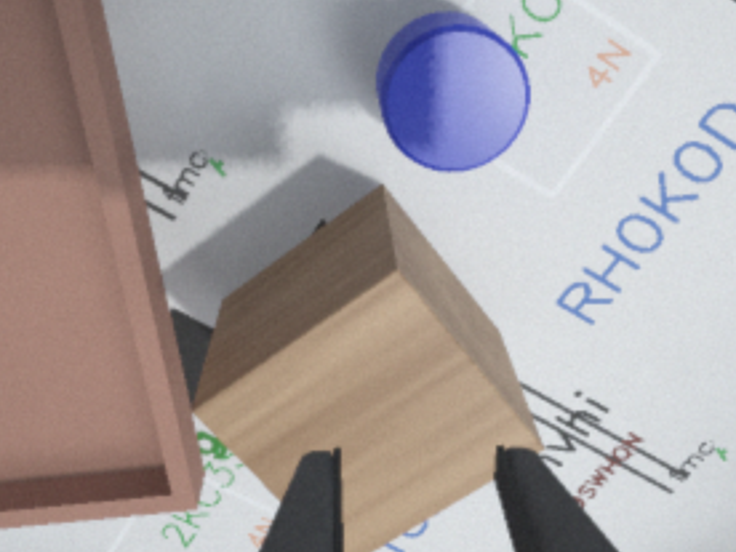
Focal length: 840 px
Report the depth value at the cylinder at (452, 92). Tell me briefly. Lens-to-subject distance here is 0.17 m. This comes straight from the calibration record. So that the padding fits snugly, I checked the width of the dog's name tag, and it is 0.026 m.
0.17 m.
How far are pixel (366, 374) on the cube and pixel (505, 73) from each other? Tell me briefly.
It comes to 0.07 m.
